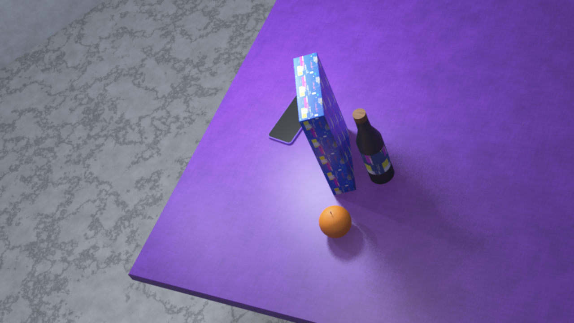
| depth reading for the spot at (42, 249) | 3.57 m |
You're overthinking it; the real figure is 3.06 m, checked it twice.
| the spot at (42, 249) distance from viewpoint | 3.06 m |
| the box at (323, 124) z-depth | 1.65 m |
